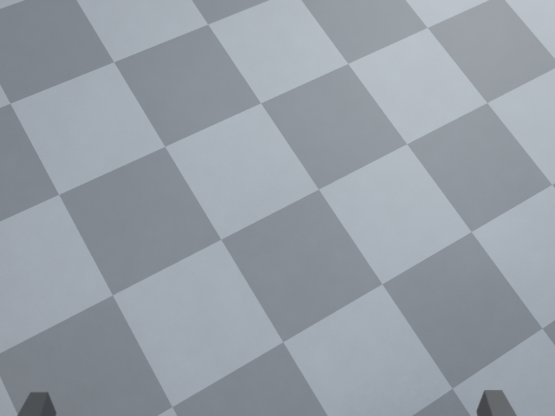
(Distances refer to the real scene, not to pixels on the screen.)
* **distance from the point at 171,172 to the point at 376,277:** 6.9 cm.
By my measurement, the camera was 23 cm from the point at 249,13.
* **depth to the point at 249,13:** 23 cm.
